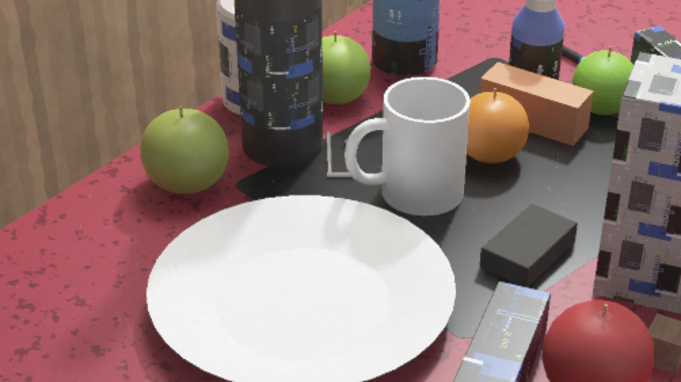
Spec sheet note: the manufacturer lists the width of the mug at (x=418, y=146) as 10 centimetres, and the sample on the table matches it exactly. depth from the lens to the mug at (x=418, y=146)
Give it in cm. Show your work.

True span = 10.0 cm, as given
Edges: (348, 141), (466, 149)
Apparent span = √((466 − 348)² + (149 − 141)²) = 118 px
Focal length ≈ 1360 px
Distance from the camera = focal length × true span / apparent span = 1360 × 10.0 / 118 = 115.3 cm
